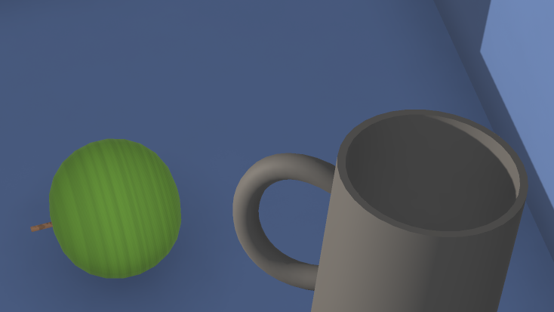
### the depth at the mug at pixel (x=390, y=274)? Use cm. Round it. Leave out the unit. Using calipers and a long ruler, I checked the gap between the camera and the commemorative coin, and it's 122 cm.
72

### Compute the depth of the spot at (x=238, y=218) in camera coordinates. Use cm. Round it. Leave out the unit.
76

